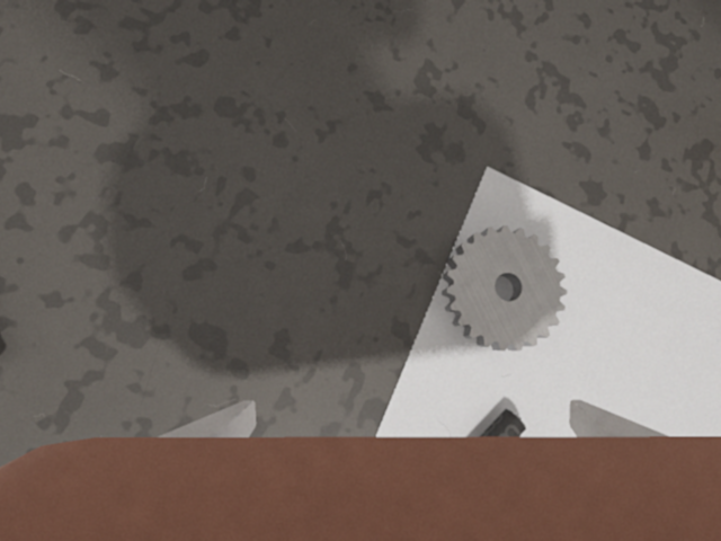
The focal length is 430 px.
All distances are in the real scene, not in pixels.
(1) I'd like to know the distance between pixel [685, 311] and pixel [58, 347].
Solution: Approximately 250 mm
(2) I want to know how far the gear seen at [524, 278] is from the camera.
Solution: Approximately 167 mm
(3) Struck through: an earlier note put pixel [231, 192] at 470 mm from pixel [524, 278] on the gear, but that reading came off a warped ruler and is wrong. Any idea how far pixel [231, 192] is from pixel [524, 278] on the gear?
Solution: Approximately 121 mm
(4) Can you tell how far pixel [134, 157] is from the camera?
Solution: Approximately 175 mm
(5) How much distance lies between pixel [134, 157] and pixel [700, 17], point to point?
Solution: Approximately 277 mm
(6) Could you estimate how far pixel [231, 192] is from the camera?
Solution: Approximately 175 mm
